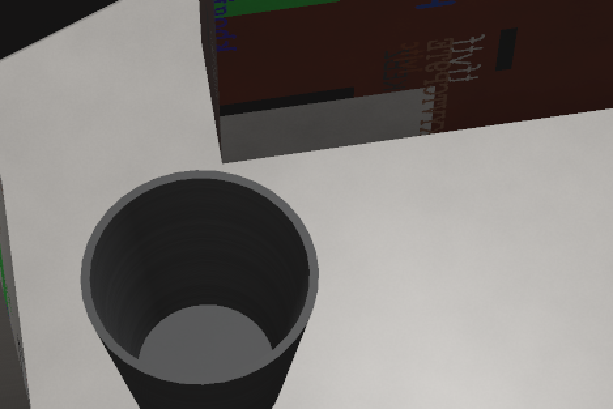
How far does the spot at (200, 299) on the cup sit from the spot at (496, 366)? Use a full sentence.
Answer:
From the spot at (200, 299) on the cup to the spot at (496, 366) it is 4.2 in.
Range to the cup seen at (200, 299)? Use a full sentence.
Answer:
The cup seen at (200, 299) sits 34.8 in from the camera.
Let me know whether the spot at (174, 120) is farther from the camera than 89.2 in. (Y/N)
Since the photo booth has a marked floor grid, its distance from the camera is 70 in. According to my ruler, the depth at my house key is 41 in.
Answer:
N
